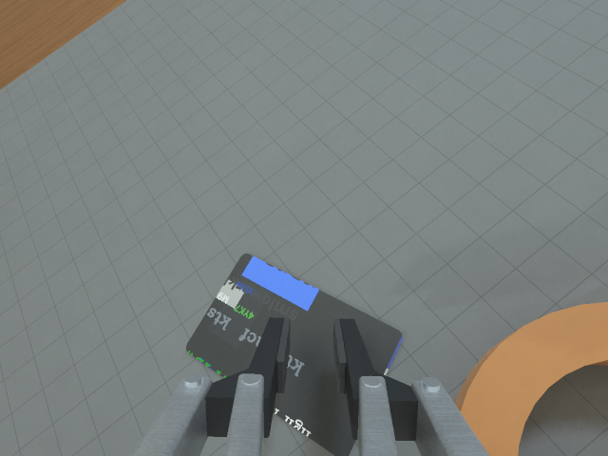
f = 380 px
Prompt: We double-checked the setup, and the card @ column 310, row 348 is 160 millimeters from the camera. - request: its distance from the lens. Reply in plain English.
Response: The stated value is 160 millimeters.

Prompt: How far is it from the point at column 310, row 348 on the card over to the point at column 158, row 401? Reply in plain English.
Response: Straight line: 72 millimeters.

